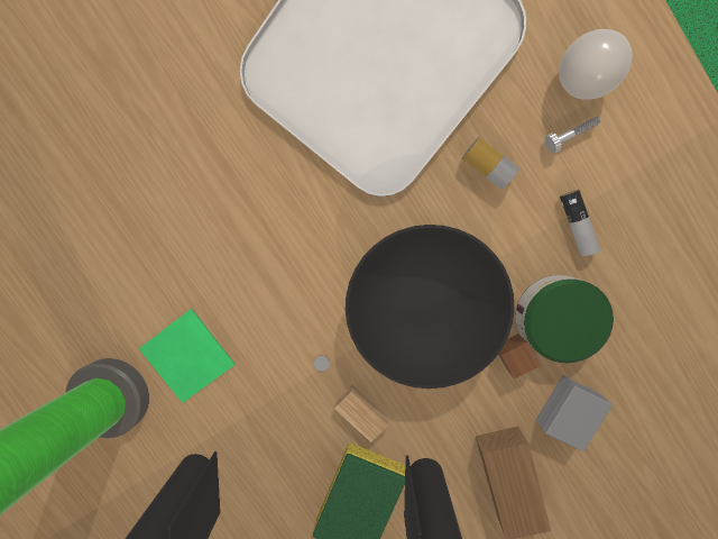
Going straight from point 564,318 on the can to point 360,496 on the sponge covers 29 cm.
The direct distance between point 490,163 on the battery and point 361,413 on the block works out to 29 cm.
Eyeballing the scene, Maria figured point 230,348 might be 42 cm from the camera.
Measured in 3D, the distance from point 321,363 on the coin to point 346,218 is 16 cm.
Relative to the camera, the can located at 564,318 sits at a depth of 38 cm.
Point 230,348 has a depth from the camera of 45 cm.
